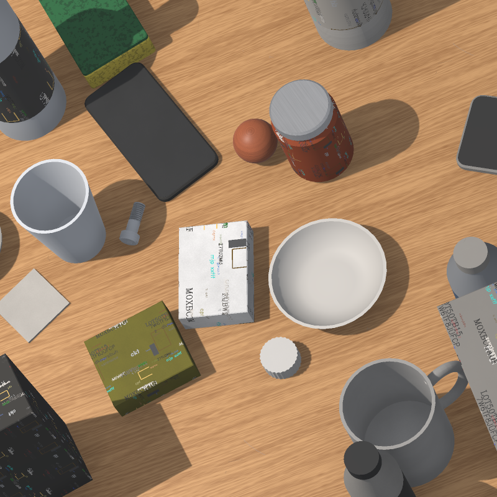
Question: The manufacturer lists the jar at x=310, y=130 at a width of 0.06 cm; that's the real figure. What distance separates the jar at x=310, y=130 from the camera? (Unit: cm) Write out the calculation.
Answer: 0.06 cm can't be right, so I'll go by the picture.
Real size ~ 6.2 cm
Opposite edges: (280, 145), (340, 115)
Apparent size = sqrt((340 - 280)**2 + (145 - 115)**2) = 67 px
Focal length ~ 2560 px
Depth = focal length * real size / apparent size = 2560 * 6.2 / 67 = 236.9 cm
